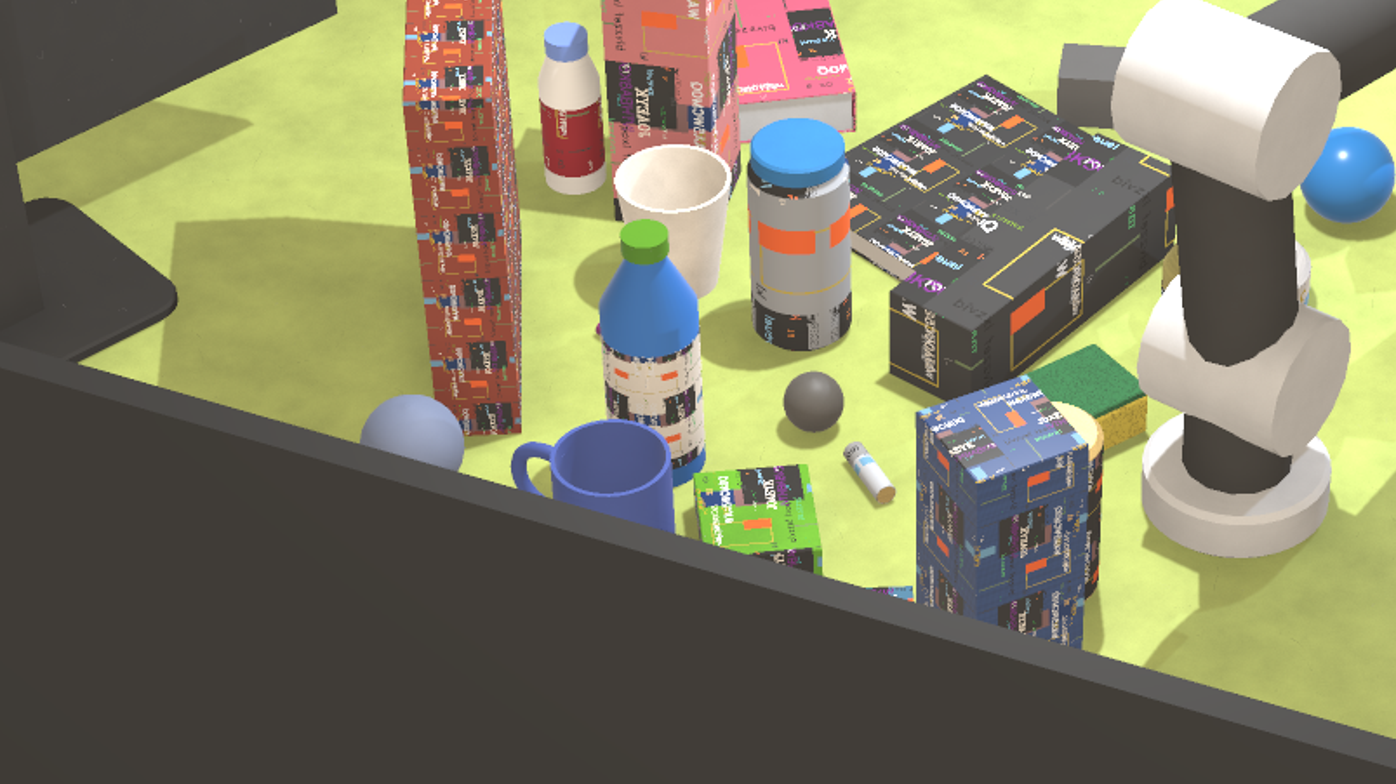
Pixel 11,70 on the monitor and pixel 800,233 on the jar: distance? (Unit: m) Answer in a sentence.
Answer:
Between pixel 11,70 on the monitor and pixel 800,233 on the jar, the distance is 0.53 metres.
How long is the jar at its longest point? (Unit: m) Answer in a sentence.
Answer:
The span of the jar along its longest direction is 0.16 metres.
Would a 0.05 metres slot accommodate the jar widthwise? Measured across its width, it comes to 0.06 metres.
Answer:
no
